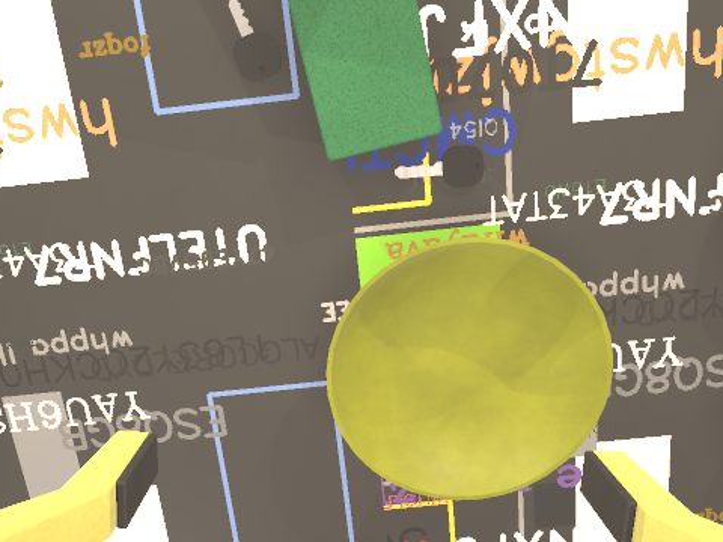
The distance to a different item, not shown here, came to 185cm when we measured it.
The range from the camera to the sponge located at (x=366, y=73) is 34cm.
